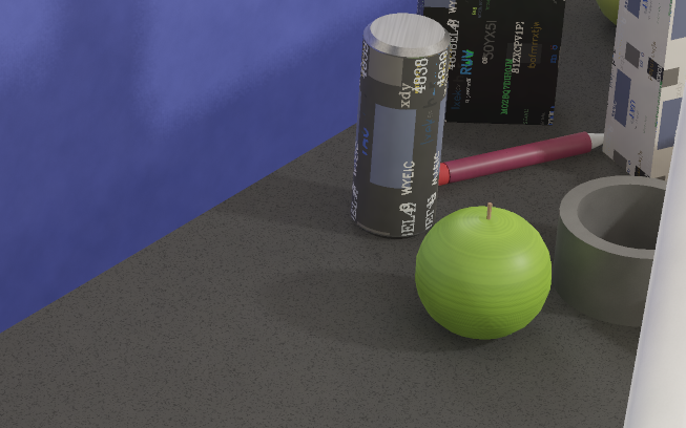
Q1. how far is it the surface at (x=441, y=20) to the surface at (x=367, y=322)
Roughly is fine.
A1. Around 26cm

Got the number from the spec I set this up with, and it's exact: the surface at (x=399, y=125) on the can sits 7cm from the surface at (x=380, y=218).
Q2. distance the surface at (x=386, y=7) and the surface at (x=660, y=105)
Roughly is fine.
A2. Around 80cm

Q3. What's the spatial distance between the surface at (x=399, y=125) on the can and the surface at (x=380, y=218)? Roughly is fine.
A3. 7cm

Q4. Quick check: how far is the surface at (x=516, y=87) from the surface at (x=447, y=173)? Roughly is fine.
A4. Around 10cm

